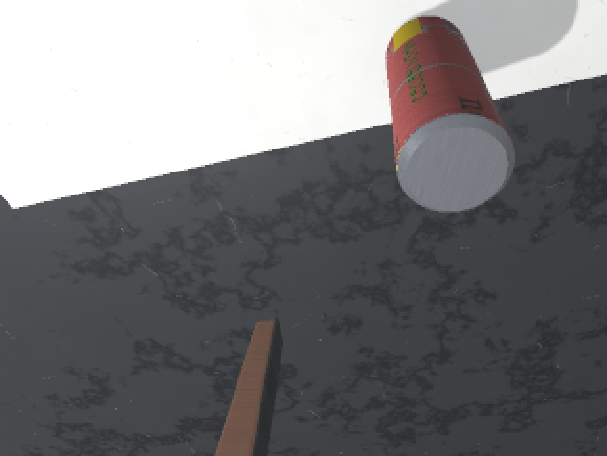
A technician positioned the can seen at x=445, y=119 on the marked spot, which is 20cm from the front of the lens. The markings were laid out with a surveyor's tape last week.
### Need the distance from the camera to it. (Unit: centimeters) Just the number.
20

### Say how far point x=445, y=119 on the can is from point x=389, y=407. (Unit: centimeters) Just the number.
48.3

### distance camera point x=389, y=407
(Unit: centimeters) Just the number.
60.3

